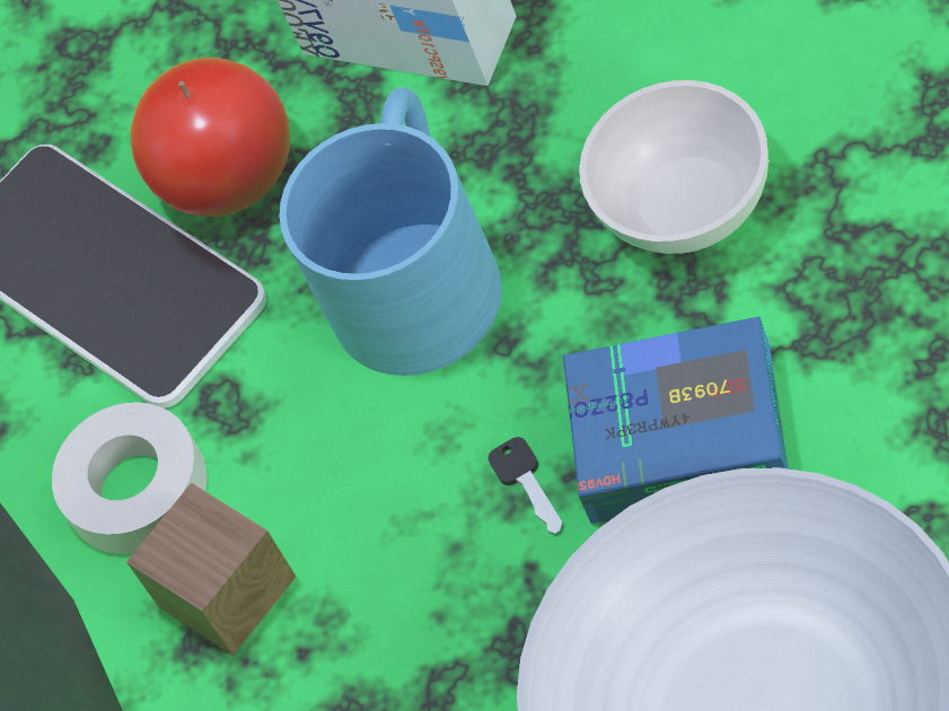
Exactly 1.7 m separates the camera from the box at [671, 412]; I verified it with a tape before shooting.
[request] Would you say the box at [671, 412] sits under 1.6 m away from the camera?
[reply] nope
